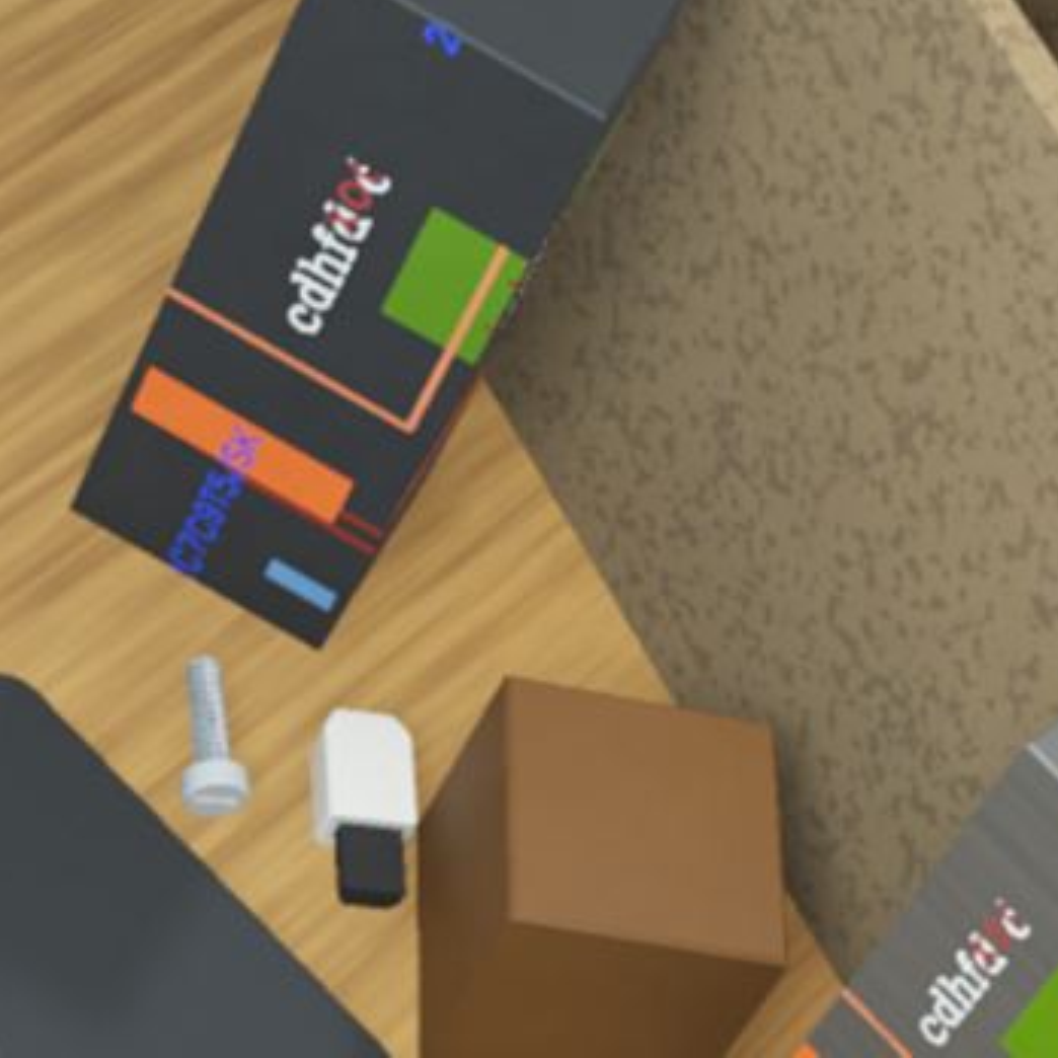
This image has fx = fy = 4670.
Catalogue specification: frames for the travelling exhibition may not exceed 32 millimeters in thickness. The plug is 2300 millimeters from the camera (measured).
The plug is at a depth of 2300 millimeters.
